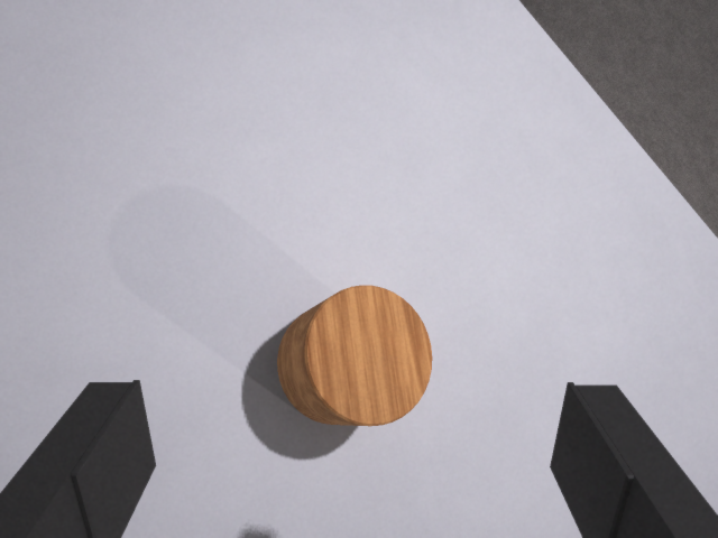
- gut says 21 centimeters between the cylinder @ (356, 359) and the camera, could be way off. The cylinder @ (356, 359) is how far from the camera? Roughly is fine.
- 17 centimeters
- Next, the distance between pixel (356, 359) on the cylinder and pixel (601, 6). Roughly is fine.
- 202 centimeters
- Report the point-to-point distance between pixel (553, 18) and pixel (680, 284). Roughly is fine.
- 161 centimeters
